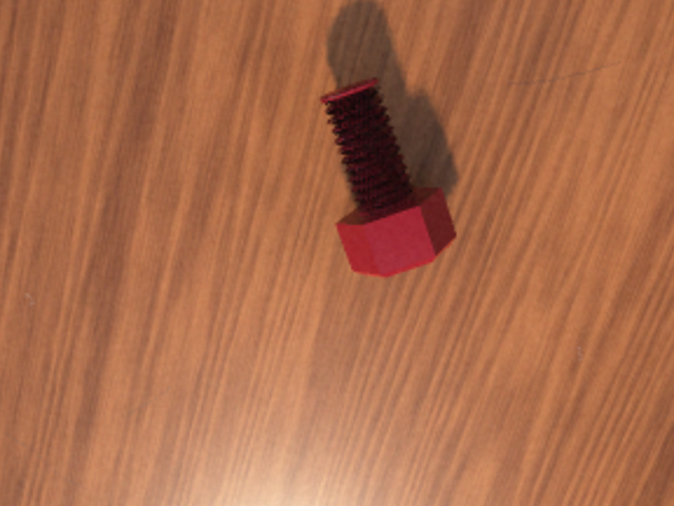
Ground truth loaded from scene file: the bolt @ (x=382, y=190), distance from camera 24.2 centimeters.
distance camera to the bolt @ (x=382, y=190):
24.2 centimeters
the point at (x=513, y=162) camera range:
26.2 centimeters
